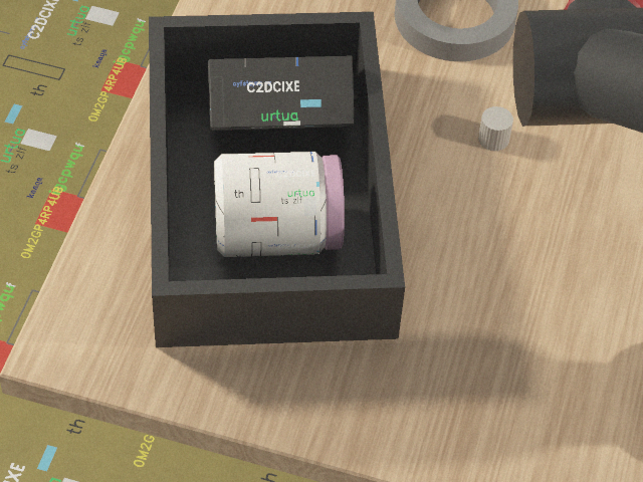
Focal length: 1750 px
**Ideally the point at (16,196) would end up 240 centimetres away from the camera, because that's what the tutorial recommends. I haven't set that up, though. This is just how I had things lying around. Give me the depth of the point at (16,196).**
270 centimetres.

